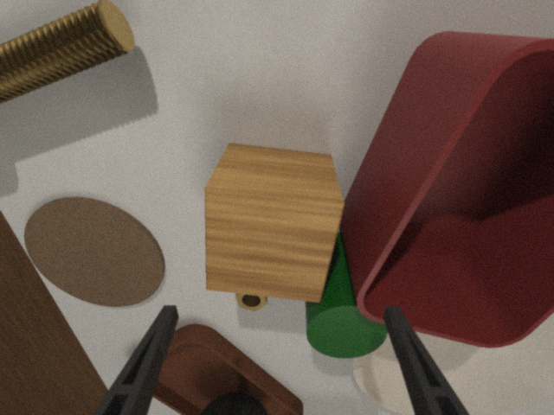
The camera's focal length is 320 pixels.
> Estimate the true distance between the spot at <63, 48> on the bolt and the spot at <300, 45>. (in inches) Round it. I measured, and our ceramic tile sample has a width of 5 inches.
4
